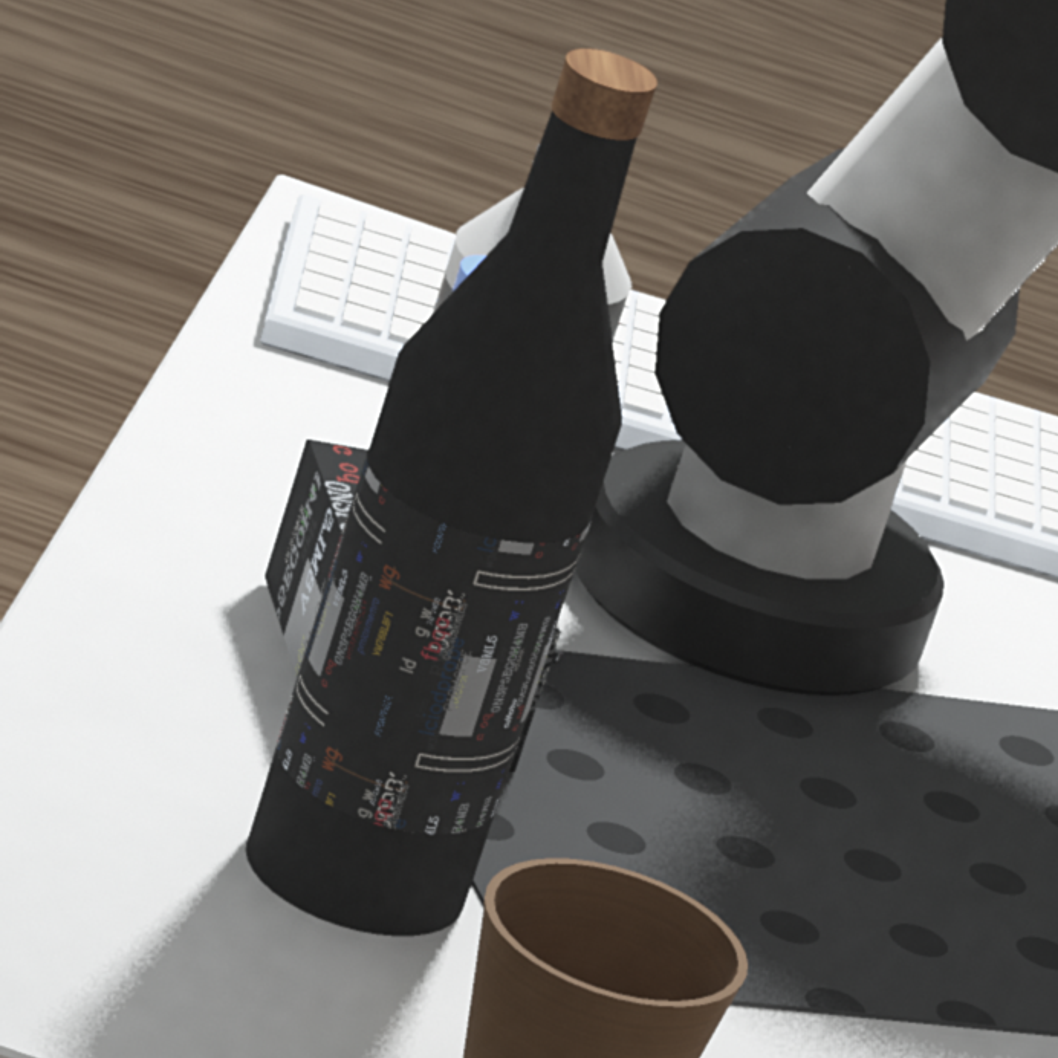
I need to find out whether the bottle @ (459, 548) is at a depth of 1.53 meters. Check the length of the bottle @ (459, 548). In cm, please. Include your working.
Depth ≈ 219.5 cm
Opposite edges: (341, 925), (614, 54)
Size in pixels = √((614 − 341)² + (925 − 54)²) = 913 px
Focal length ≈ 6790 px
True size = depth × size in pixels / focal length = 219.5 × 913 / 6790 = 29.5 cm
